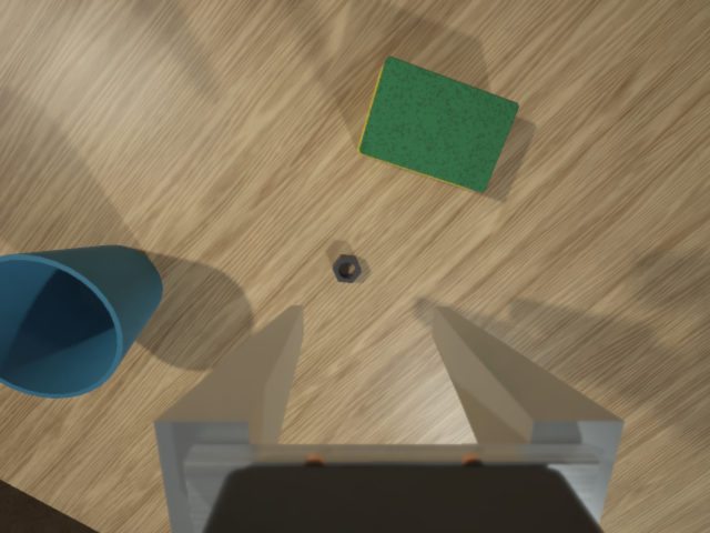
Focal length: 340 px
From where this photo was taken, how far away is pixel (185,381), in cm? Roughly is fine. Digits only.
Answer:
29
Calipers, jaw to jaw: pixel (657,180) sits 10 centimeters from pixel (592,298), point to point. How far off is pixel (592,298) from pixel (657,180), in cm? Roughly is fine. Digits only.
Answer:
10
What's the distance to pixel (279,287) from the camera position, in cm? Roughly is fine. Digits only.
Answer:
27
